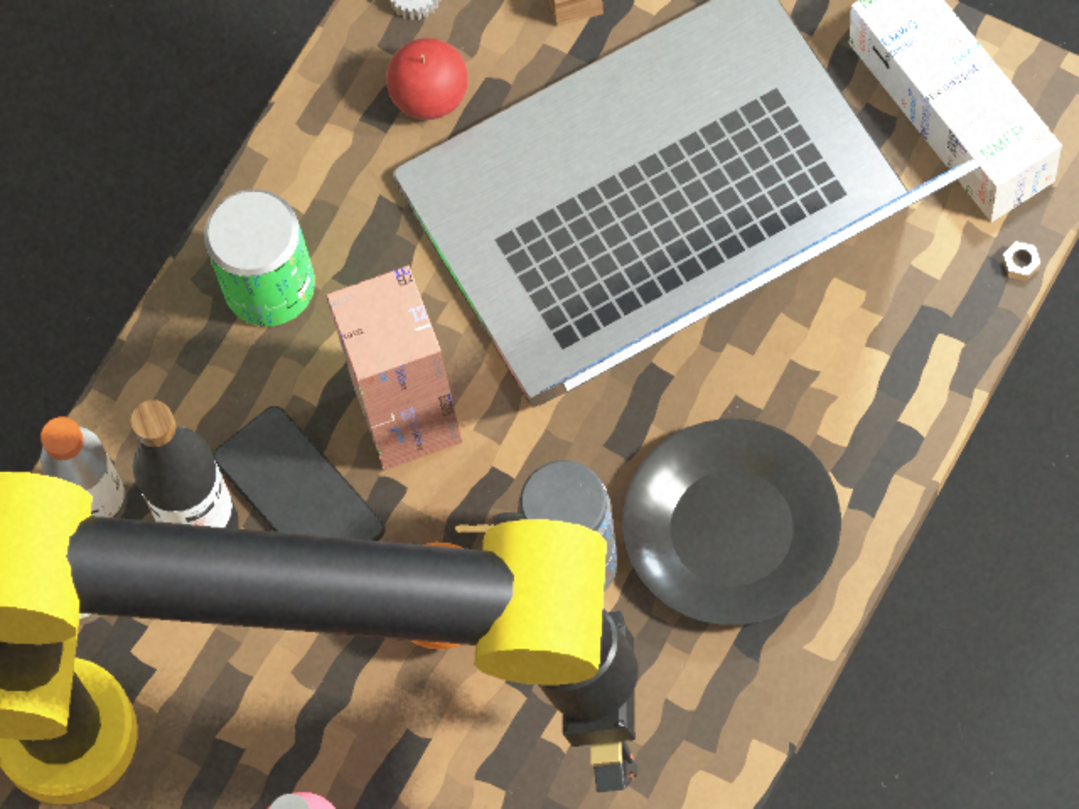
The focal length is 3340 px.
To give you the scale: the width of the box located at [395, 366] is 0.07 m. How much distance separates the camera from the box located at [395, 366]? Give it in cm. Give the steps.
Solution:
Physical size = 7.0 cm (given)
Edges: (352, 382), (440, 353)
Size in the image = sqrt((440 - 352)^2 + (382 - 353)^2) = 93 px
Distance from the camera = focal length * physical size / size in the image = 3340 * 7.0 / 93 = 251.4 cm
